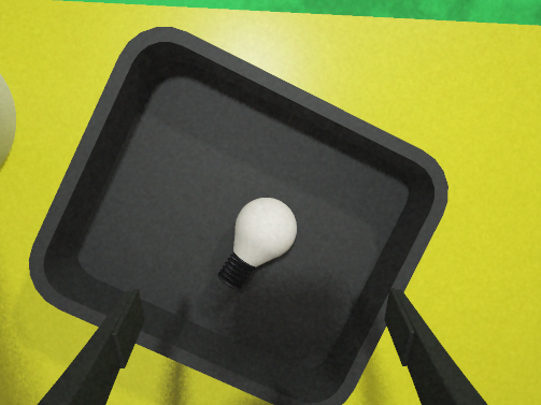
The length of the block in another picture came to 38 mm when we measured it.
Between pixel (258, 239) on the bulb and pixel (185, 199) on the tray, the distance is 61 mm.
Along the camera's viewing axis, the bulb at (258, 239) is 195 mm out.
